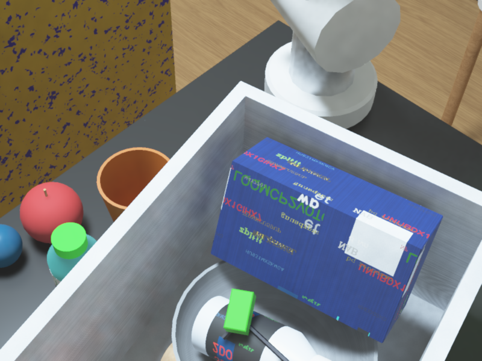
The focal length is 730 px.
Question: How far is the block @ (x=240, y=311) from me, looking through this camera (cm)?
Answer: 57.1 cm

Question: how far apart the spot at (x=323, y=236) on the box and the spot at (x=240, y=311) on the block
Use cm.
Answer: 8.9 cm

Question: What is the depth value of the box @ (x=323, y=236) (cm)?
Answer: 58.2 cm

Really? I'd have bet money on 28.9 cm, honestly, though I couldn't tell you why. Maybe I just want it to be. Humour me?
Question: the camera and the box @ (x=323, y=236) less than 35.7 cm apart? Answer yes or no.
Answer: No

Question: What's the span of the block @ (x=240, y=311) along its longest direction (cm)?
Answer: 3.4 cm

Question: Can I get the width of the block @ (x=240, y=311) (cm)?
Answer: 2 cm

